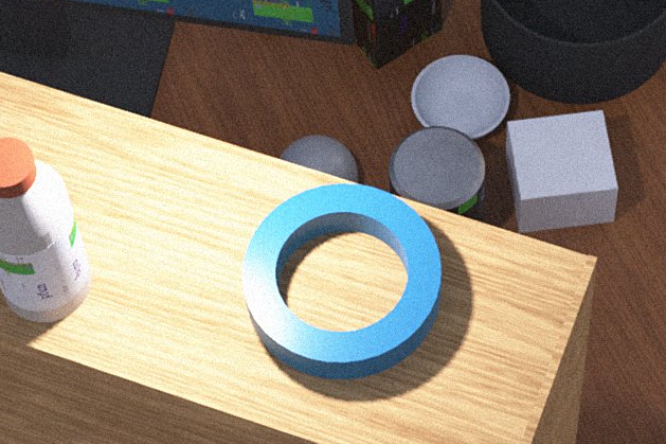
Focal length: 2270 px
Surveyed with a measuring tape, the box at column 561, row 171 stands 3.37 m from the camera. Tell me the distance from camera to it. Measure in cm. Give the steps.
Depth = 337.0 cm (your figure)
No estimate is needed, so the answer is 337.0 cm.
